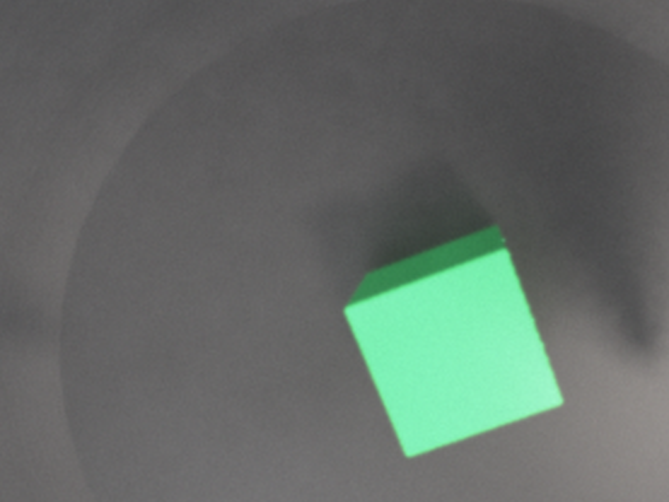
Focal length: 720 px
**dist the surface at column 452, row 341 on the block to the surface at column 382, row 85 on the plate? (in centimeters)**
About 4.9 centimetres.

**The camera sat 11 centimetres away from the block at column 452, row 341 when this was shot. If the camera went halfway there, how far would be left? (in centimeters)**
5.5 centimetres.

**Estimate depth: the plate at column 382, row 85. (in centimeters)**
About 13.1 centimetres.

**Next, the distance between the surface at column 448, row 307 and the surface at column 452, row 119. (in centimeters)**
About 3.9 centimetres.

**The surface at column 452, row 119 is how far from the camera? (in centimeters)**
About 13 centimetres.

